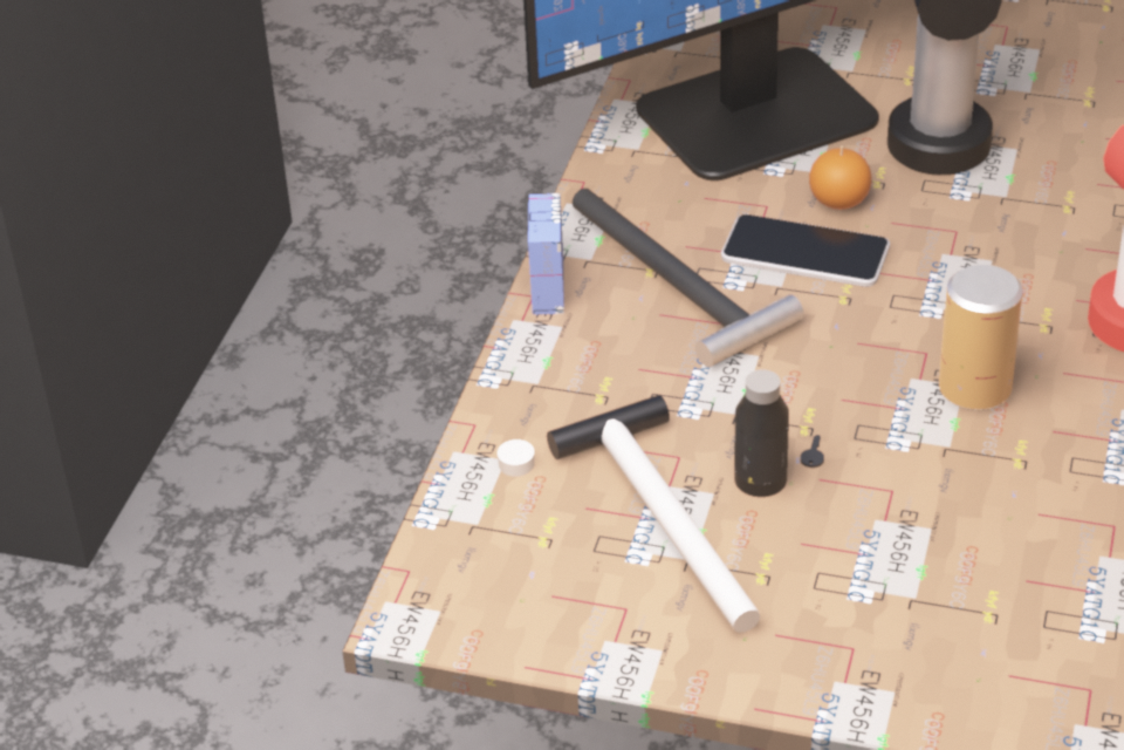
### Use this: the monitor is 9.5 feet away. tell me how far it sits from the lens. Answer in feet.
Relative to the camera, the monitor sits at a depth of 9.5 feet.

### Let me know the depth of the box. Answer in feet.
The box is at a depth of 8.4 feet.

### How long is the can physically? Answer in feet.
The longest visible dimension of the can is 0.5 feet.

